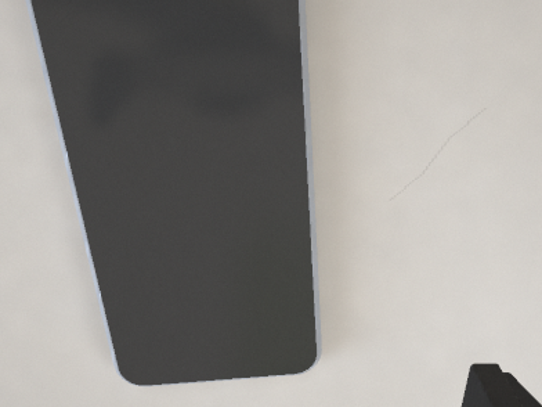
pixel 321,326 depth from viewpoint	22.3 cm.
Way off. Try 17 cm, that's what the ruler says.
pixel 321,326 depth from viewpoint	17 cm.
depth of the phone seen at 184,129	13.9 cm.
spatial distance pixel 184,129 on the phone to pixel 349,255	5.5 cm.
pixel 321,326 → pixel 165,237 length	5.2 cm.
